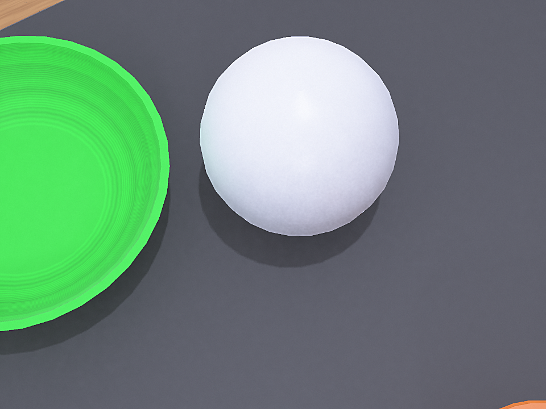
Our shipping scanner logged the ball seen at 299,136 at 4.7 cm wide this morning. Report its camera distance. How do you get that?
Real span = 4.7 cm, as given
Opposite edges: (229, 206), (369, 66)
Span in the image = sqrt((369 - 229)^2 + (206 - 66)^2) = 198 px
Focal length: about 860 px
Depth = focal length * real span / span in the image = 860 * 4.7 / 198 = 20.4 cm
